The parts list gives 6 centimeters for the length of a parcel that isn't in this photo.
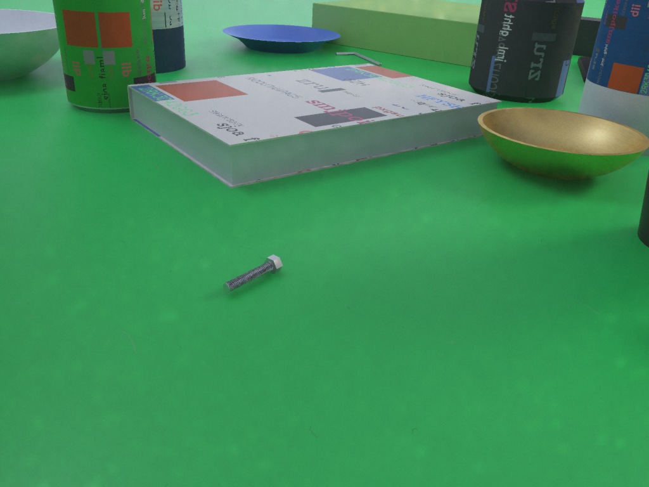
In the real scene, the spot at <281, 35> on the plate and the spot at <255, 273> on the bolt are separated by 60.8 centimeters, point to point.
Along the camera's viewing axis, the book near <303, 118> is 35.4 centimeters out.
